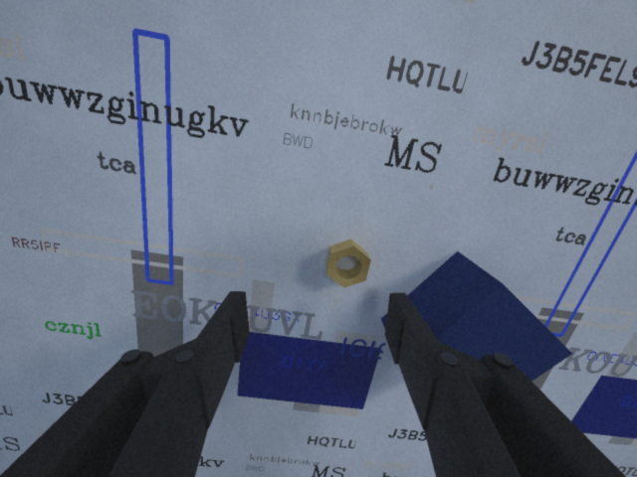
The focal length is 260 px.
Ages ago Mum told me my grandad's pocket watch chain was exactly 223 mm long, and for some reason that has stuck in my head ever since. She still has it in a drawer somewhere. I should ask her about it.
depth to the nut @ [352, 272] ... 132 mm
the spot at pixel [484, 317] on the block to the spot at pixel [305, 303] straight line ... 83 mm
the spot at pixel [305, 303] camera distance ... 143 mm
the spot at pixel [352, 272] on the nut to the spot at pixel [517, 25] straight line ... 121 mm
